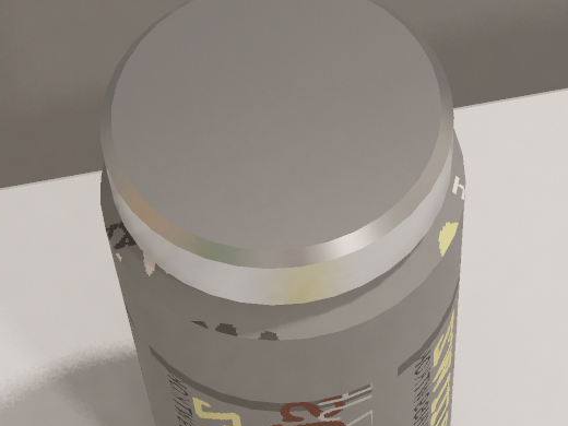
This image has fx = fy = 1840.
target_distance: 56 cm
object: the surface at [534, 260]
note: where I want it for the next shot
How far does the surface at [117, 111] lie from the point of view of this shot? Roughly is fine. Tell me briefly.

The range from the camera to the surface at [117, 111] is 29 cm.

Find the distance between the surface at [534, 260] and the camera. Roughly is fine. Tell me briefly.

The depth of the surface at [534, 260] is 41 cm.

